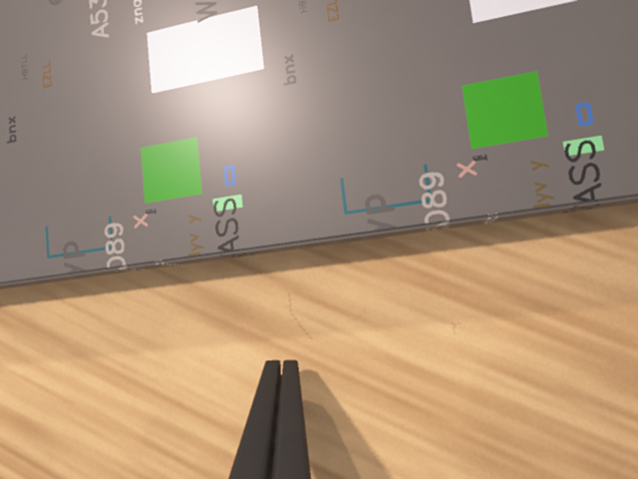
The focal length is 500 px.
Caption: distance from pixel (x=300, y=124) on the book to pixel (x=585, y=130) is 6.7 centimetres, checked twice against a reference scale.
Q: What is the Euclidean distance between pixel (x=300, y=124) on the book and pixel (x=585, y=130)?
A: I get 6.7 centimetres.
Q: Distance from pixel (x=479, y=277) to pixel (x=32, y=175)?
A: I get 12.9 centimetres.
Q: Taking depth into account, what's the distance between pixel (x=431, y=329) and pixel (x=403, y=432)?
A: It comes to 2.7 centimetres.
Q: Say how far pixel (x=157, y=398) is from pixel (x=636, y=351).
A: 12.5 centimetres
